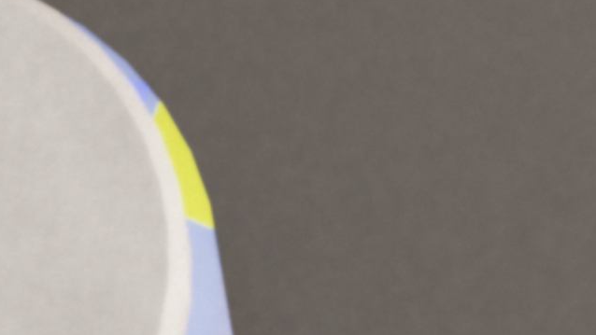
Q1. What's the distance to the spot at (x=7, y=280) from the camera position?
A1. Roughly 39.6 cm

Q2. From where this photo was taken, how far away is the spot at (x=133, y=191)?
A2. Roughly 39.8 cm

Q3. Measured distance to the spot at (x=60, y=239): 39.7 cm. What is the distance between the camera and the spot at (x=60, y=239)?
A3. 39.7 cm

